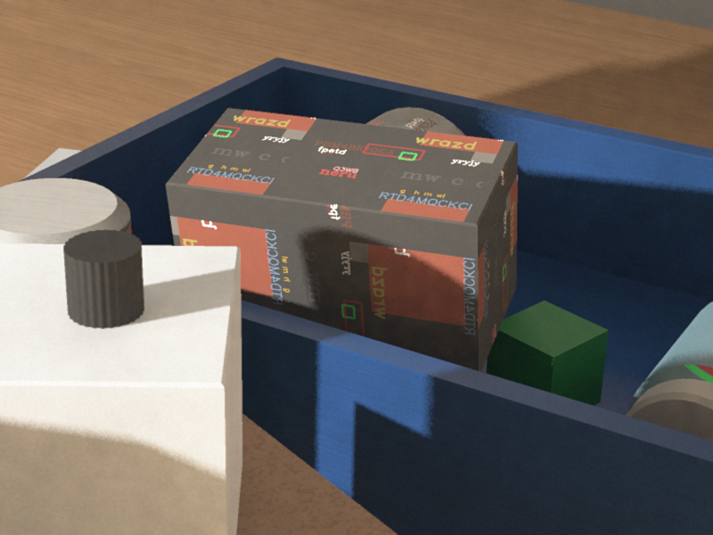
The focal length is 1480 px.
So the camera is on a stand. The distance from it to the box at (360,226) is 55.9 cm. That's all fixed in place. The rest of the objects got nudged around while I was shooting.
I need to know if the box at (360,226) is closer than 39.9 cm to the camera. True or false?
False
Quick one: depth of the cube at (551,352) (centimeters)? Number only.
59.2
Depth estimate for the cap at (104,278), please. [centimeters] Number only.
35.8
